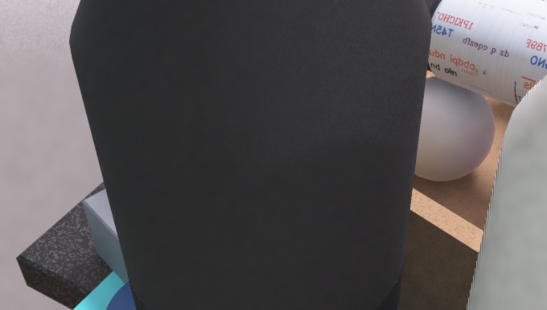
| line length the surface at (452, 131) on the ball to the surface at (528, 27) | 7.8 cm |
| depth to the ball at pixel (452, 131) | 41.9 cm |
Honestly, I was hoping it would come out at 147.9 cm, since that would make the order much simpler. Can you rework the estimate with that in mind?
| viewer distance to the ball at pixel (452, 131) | 41.9 cm |
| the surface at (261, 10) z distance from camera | 13.9 cm |
